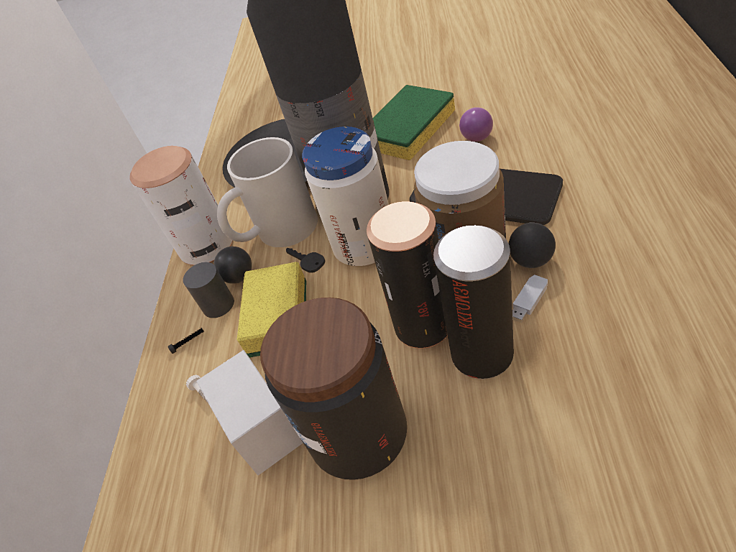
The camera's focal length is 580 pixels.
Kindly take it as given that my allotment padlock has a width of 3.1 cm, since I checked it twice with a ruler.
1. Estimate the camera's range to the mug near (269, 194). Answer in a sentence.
Seen from the camera, the mug near (269, 194) lies at a depth of 59 cm.
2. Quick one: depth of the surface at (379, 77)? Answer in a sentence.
Measured from the camera, the surface at (379, 77) is 85 cm away.
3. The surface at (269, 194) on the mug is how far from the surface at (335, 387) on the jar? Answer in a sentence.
The segment joining the surface at (335, 387) on the jar and the surface at (269, 194) on the mug has a length of 29.1 cm.
